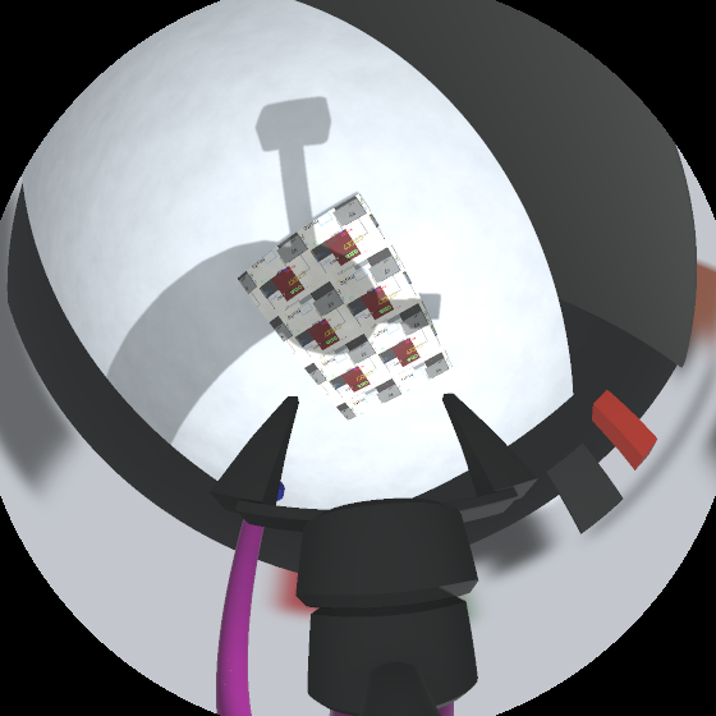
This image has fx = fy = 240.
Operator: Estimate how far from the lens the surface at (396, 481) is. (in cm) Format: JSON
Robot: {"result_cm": 42}
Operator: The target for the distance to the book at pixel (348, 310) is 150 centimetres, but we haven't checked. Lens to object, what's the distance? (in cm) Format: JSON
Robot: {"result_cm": 25}
